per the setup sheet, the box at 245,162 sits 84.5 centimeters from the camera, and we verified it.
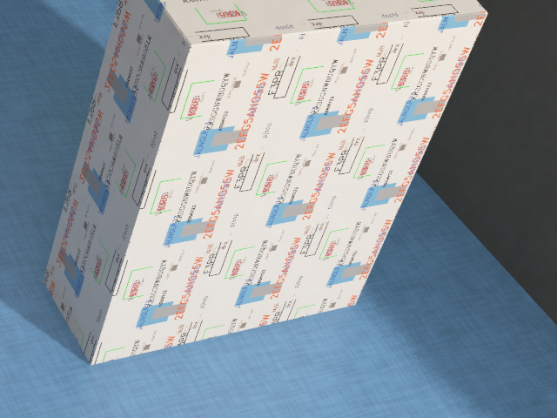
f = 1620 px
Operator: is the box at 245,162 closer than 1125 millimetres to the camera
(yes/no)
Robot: Yes.
